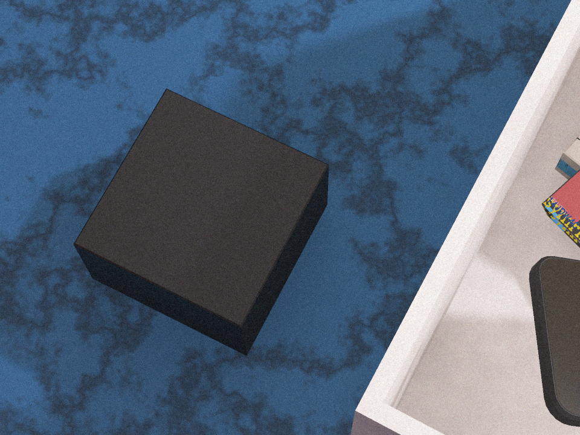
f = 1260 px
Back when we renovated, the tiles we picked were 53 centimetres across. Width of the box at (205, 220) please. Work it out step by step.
Depth: about 69.1 cm
Endpoints: (115, 173), (294, 264)
Size in pixels = sqrt((294 - 115)^2 + (264 - 173)^2) = 201 px
Real size = depth * size in pixels / focal length = 69.1 * 201 / 1260 = 11.0 cm
